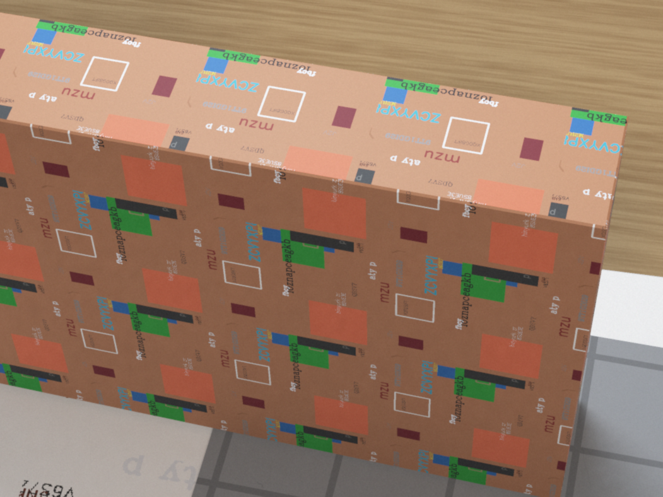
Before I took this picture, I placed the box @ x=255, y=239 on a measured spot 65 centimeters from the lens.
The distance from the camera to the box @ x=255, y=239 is 65 centimeters.
